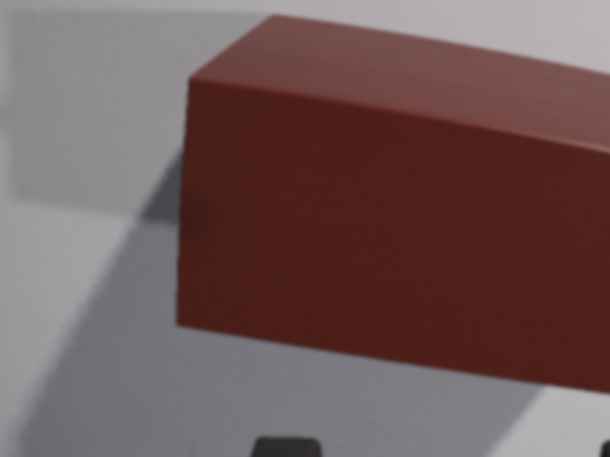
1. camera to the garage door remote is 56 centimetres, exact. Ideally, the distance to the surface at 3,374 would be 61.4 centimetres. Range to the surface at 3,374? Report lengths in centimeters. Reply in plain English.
It's roughly 33.9 centimetres from the lens.
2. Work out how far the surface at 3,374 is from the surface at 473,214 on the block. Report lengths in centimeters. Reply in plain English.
I'd say 24.1 centimetres.
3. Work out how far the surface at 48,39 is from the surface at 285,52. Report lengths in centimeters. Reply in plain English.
Roughly 11.1 centimetres in a straight line.
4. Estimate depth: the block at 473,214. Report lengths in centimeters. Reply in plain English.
18 centimetres, roughly.
